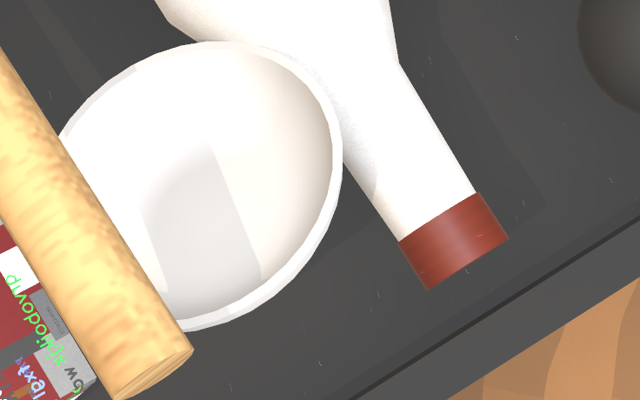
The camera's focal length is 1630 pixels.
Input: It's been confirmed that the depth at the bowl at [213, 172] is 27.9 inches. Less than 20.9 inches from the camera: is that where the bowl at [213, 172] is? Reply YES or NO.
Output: NO
